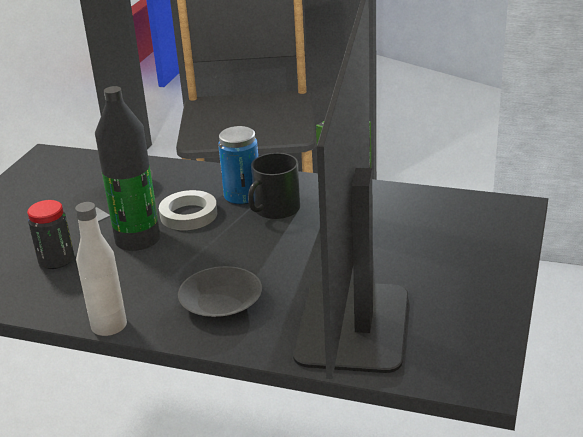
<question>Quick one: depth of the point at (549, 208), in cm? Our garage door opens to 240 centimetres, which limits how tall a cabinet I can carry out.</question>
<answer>283.3 centimetres</answer>
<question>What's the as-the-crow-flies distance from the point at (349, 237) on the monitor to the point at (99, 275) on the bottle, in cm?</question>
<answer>40.8 centimetres</answer>
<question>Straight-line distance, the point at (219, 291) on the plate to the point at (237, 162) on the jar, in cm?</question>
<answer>31.2 centimetres</answer>
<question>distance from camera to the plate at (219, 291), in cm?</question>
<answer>154.8 centimetres</answer>
